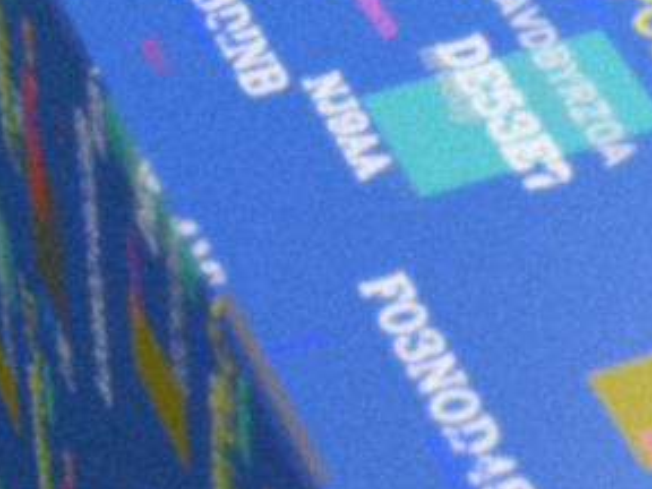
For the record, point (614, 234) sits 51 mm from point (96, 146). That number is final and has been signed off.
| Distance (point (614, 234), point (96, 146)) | 51 mm |
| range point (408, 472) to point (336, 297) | 20 mm |
